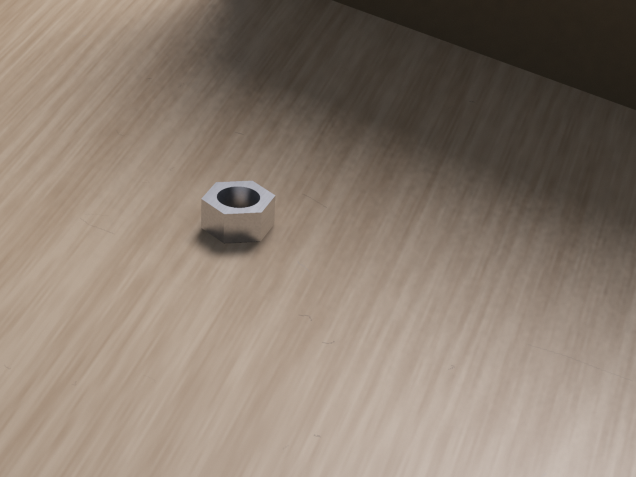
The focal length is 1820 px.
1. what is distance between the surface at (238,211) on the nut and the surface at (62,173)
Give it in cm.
6.8 centimeters
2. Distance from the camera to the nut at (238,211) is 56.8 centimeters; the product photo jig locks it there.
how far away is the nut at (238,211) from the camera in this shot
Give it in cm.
56.8 centimeters
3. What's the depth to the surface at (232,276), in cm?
55.6 centimeters
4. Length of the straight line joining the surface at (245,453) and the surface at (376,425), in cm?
3.8 centimeters
